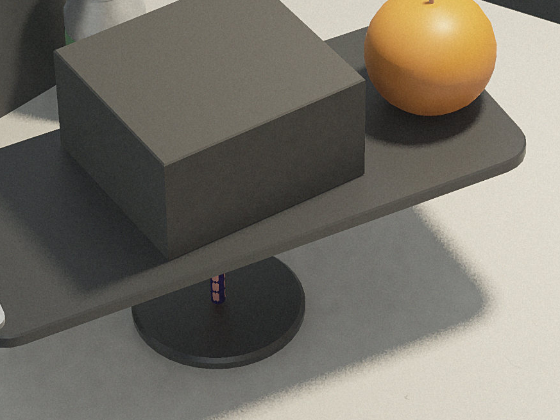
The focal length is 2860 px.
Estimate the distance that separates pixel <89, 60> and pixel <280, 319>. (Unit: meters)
0.18

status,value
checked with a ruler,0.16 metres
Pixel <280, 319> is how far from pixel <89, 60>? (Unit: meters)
0.16

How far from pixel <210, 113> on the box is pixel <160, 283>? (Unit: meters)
0.08

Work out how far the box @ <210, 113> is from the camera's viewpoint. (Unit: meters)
1.21

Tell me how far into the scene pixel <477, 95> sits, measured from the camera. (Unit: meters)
1.28

